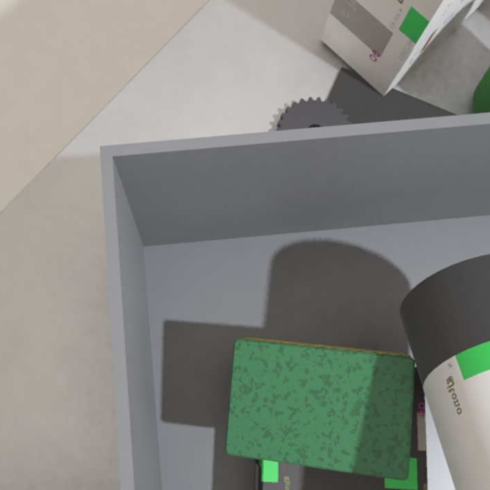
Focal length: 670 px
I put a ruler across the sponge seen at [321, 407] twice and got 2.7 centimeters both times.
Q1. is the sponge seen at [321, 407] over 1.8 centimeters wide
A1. Yes

